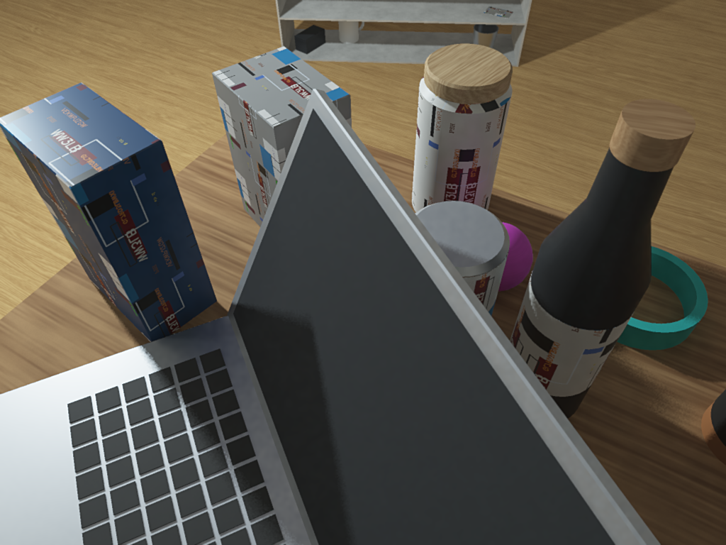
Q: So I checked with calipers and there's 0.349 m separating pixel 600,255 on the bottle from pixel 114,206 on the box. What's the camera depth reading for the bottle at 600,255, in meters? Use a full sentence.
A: The distance between the lens and the bottle at 600,255 is 0.348 m.
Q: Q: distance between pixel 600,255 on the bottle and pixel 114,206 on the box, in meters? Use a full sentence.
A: Measured in 3D, the distance from pixel 600,255 on the bottle to pixel 114,206 on the box is 0.349 m.
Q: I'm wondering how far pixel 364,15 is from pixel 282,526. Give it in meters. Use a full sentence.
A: The straight-line distance between pixel 282,526 and pixel 364,15 is 2.277 m.
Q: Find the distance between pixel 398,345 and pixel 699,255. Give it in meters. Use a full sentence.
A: The 3D distance between pixel 398,345 and pixel 699,255 comes to 1.674 m.
